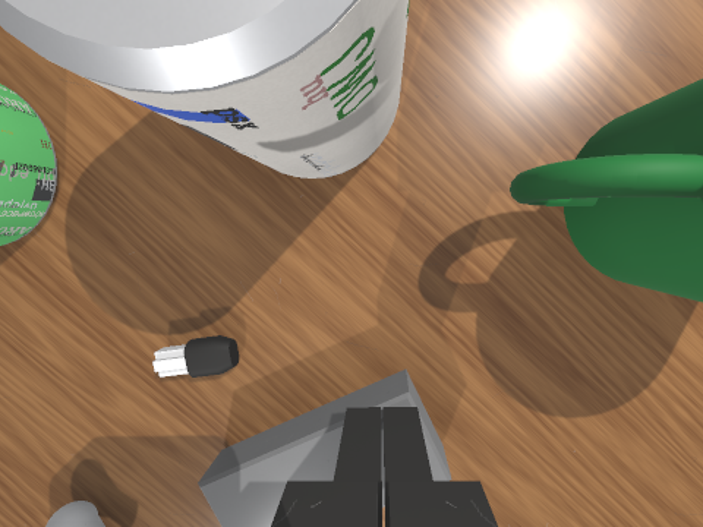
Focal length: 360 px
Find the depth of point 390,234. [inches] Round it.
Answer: approx. 6 inches
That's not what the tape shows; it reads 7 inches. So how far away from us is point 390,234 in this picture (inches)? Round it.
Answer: 7 inches
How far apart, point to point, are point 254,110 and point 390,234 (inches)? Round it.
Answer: approx. 4 inches
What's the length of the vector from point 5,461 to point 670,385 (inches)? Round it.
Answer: approx. 14 inches
